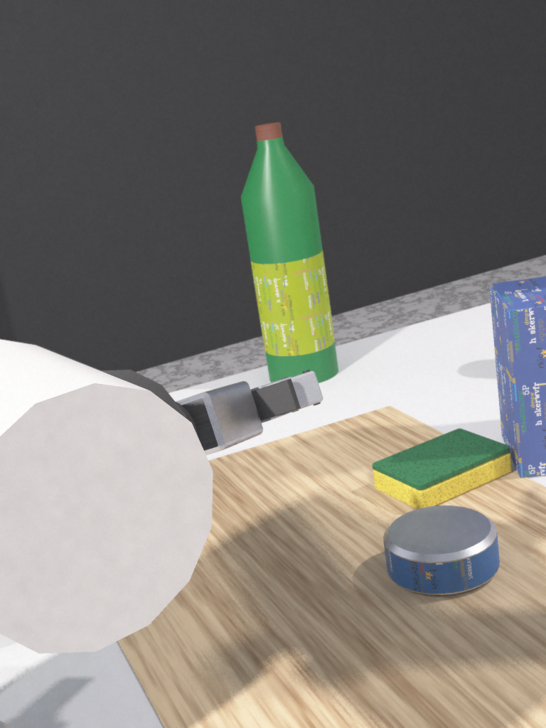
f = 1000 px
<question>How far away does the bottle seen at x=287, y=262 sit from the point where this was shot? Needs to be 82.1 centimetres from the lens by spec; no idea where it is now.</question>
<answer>117.5 centimetres</answer>
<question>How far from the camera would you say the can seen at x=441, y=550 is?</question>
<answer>72.3 centimetres</answer>
